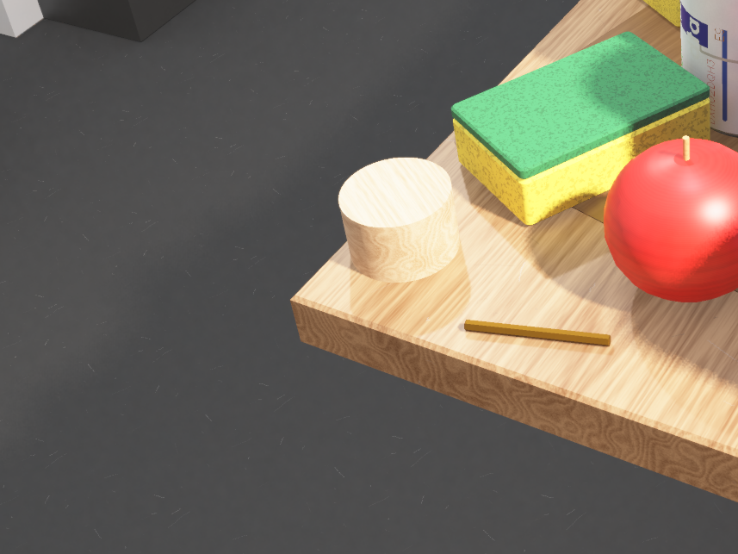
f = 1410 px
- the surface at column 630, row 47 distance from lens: 67.5cm
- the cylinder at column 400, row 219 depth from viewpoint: 60.6cm
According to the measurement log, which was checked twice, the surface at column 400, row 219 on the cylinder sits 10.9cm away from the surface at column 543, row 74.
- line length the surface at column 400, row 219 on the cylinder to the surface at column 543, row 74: 10.9cm
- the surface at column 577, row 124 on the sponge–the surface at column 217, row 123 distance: 124.1cm
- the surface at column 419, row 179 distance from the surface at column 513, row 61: 124.2cm
